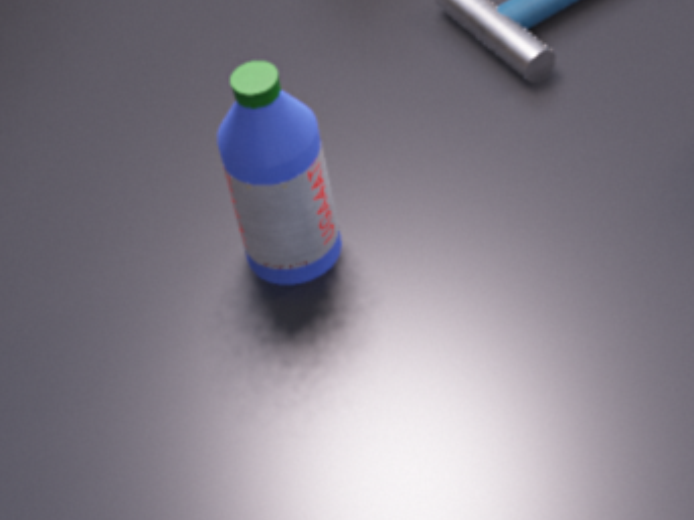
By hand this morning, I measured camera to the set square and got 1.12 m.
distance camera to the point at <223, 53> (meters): 1.73
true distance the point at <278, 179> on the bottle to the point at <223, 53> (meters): 0.27
